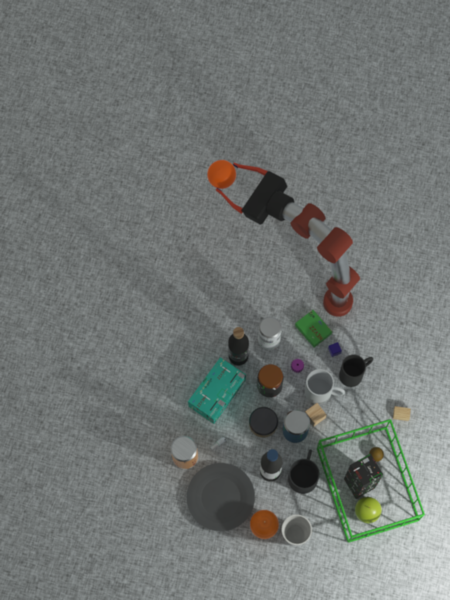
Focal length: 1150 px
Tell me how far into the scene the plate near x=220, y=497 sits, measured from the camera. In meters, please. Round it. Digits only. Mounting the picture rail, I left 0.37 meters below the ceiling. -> 3.3
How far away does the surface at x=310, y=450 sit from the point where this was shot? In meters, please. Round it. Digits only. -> 3.3
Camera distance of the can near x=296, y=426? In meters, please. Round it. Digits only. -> 3.2
